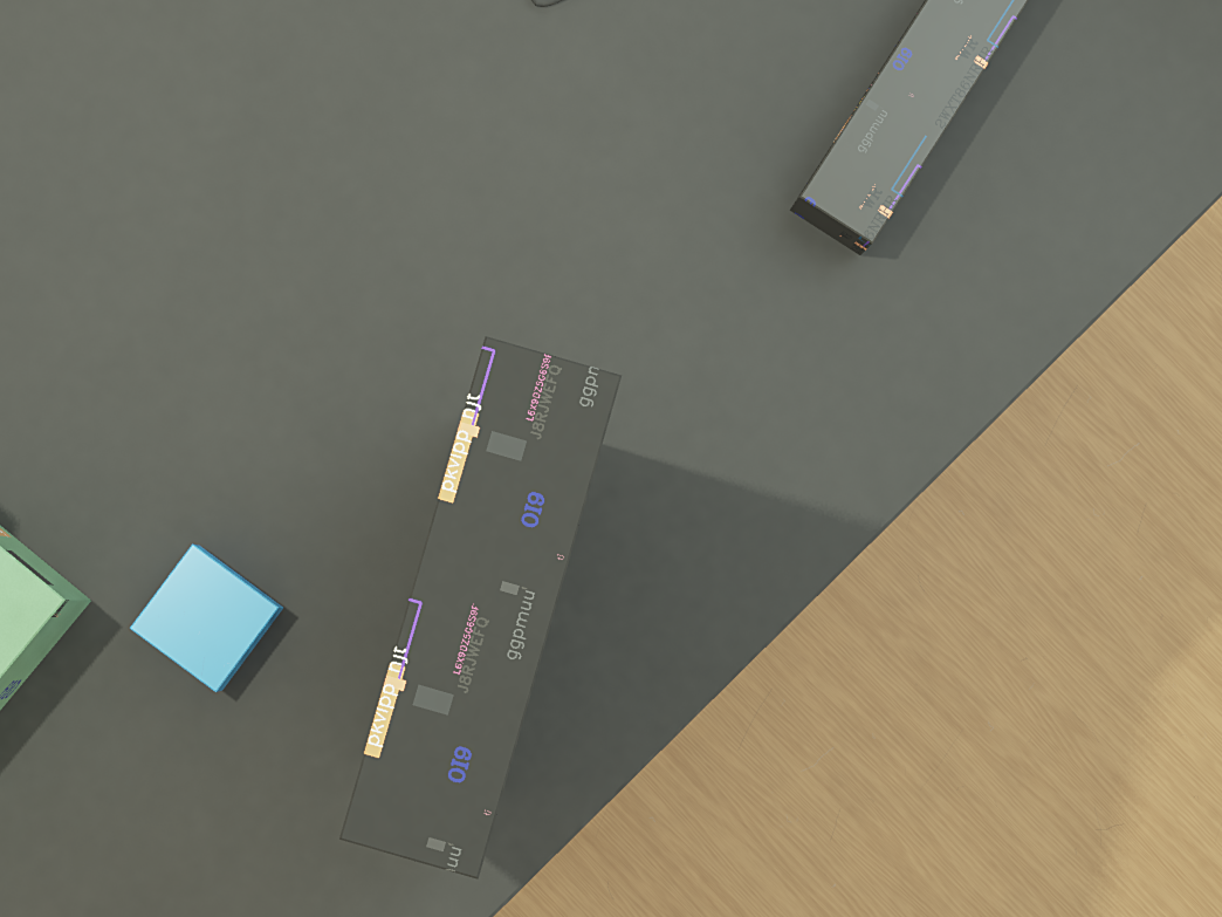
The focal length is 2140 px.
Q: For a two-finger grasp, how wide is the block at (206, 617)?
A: Around 54 mm, I'd say.
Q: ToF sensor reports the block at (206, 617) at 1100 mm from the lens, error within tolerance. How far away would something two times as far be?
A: Going by the figure you gave, it's 2200 mm.
